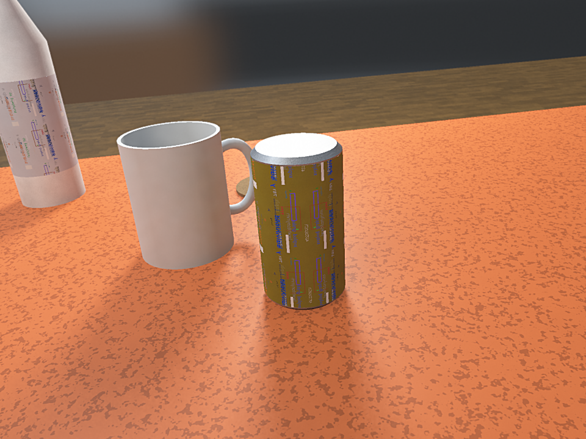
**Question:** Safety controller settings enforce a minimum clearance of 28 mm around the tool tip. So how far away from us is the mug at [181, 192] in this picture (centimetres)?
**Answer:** 41 centimeters

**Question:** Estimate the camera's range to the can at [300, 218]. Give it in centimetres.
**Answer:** 33.5 centimeters

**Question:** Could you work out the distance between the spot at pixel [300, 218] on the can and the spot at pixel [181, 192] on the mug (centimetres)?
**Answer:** 12.6 centimeters

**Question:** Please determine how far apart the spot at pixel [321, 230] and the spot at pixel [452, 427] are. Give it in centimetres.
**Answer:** 14.7 centimeters

